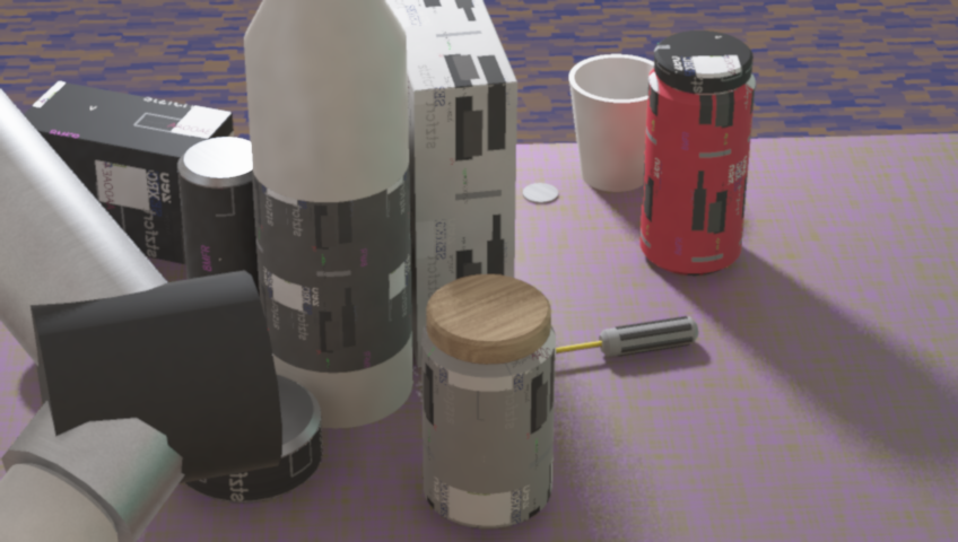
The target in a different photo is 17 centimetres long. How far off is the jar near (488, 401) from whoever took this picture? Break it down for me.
Physical size ≈ 13.9 cm
Edges: (488, 274), (488, 529)
Size in pixels = 529 − 274 = 255 px
Focal length ≈ 2160 px
Depth = focal length × physical size / size in pixels = 2160 × 13.9 / 255 = 117.7 cm
